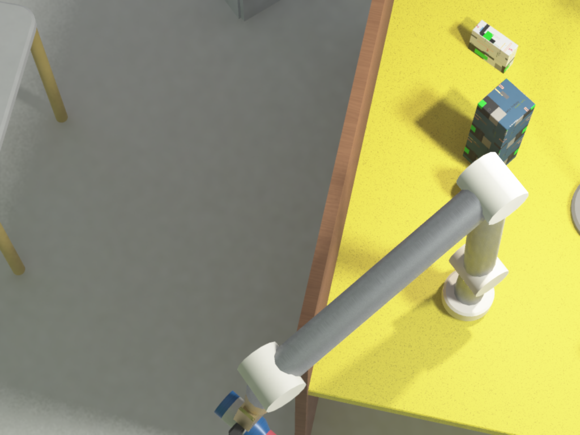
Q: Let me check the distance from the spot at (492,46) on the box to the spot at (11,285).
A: 121 centimetres
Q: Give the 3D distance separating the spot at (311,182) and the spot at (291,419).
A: 55 centimetres
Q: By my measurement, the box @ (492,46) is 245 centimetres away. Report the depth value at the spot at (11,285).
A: 300 centimetres
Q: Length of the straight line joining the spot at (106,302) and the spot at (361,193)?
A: 81 centimetres
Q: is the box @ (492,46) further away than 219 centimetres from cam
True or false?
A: true
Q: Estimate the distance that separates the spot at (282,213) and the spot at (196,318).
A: 31 centimetres
